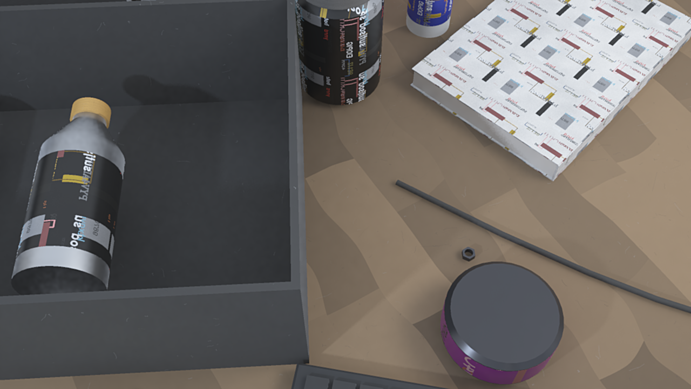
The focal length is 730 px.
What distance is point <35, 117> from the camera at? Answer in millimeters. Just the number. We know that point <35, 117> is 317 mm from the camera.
317
